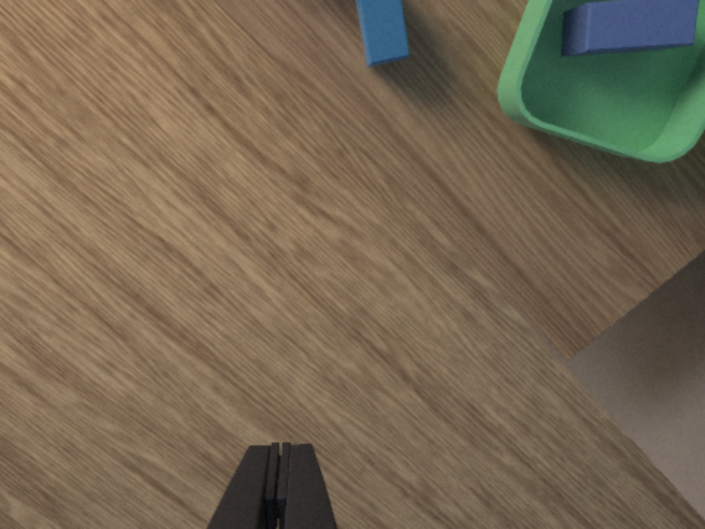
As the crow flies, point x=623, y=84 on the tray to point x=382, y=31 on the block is 19 centimeters.
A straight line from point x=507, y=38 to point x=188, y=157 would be 87 centimeters long.
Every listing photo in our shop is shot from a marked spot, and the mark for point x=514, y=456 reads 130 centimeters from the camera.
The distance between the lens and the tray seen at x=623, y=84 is 39 centimeters.
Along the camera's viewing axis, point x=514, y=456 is 130 centimeters out.
